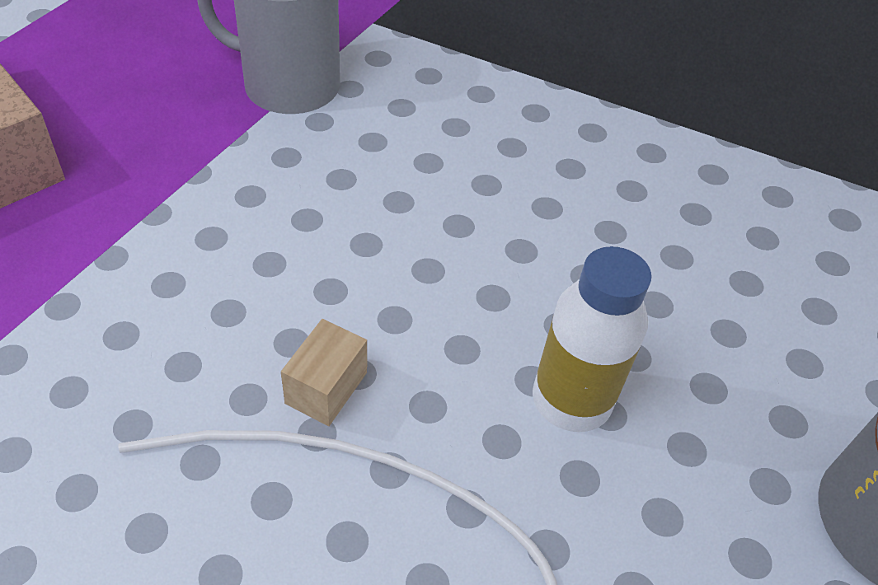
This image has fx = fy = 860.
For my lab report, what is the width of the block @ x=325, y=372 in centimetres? 3.8 cm.
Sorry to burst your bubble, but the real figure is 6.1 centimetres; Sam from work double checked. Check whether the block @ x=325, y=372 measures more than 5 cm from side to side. Yes.
